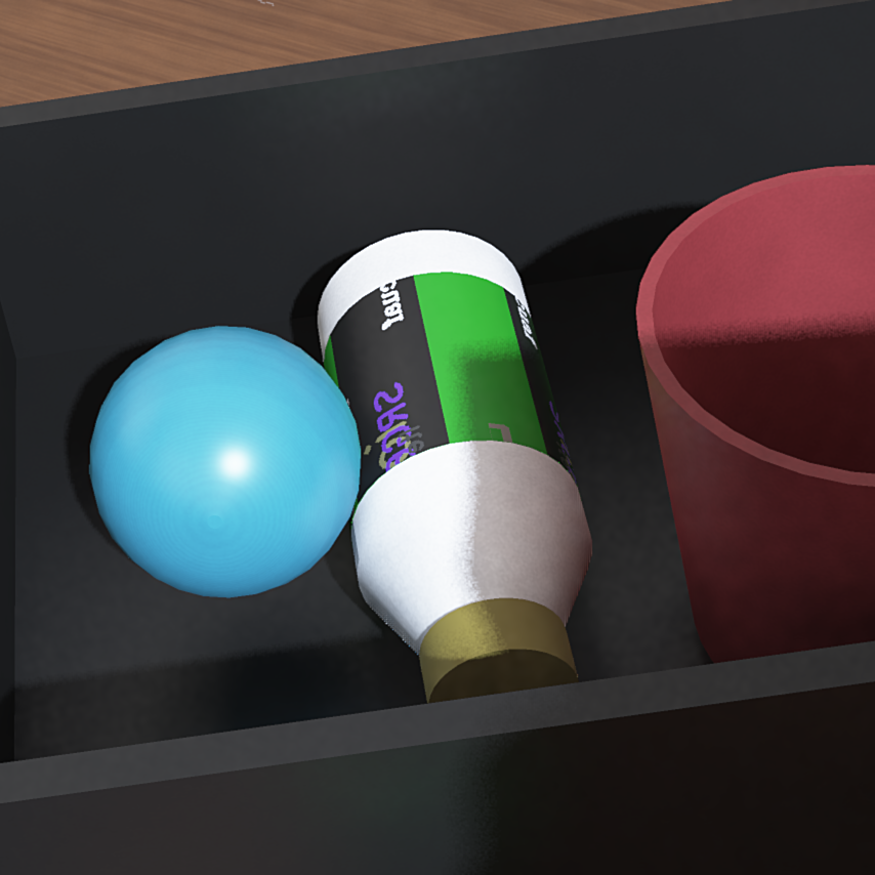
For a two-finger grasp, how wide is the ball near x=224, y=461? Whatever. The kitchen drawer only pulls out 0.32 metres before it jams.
0.055 metres
